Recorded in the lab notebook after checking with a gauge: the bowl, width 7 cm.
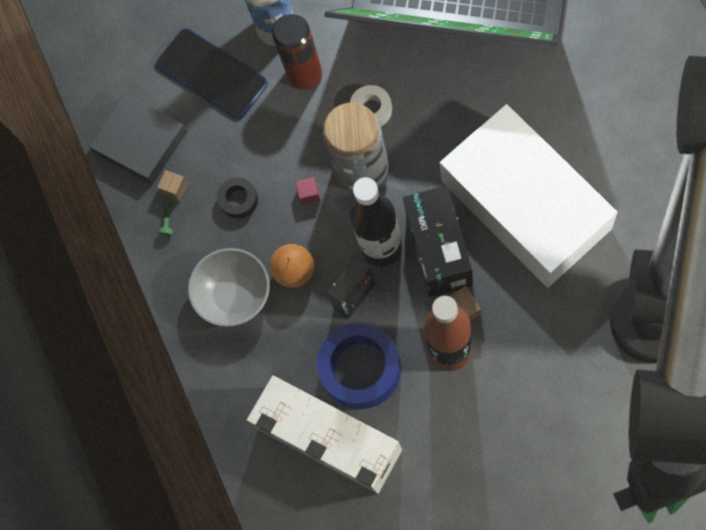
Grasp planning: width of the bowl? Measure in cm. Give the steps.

True span ≈ 7.0 cm (given)
Answer: 7.0 cm
